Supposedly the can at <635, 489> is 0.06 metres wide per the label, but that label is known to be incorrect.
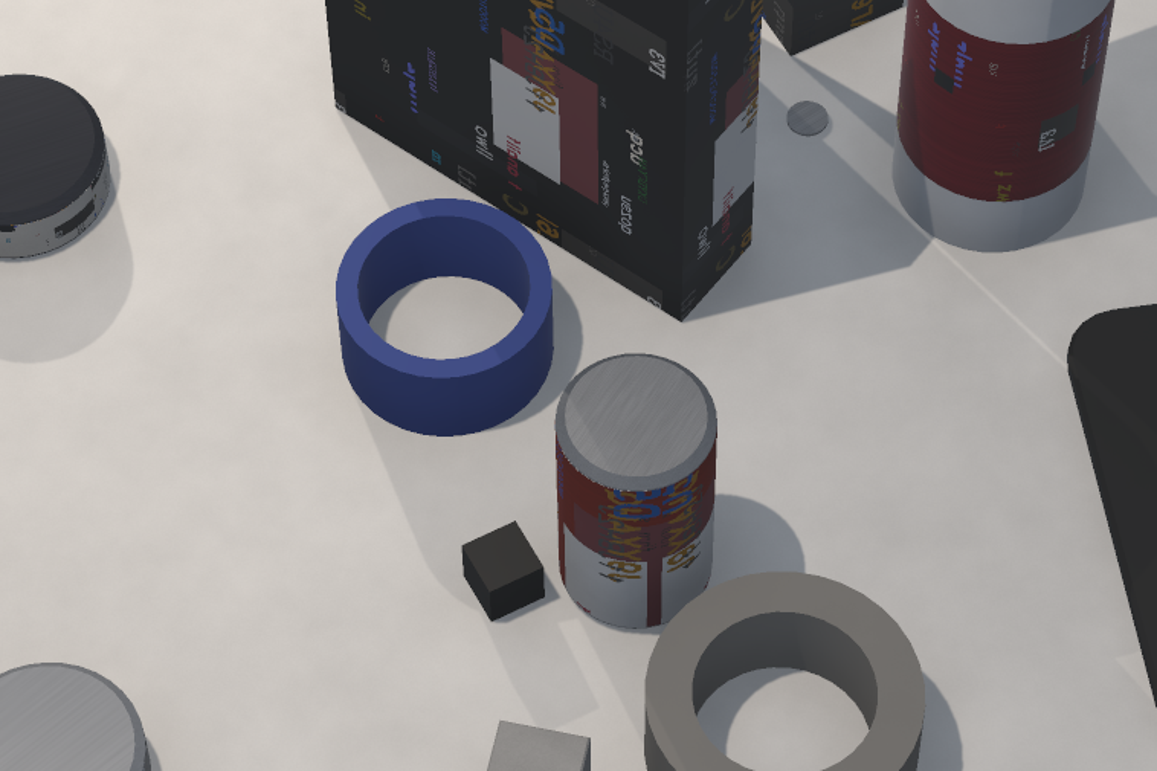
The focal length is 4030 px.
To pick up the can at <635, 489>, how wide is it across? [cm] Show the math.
Distance from the camera: about 165.3 cm
Endpoints: (557, 490), (713, 490)
Size in the image = 713 - 557 = 156 px
Actual size = distance from the camera * size in the image / focal length = 165.3 * 156 / 4030 = 6.4 cm
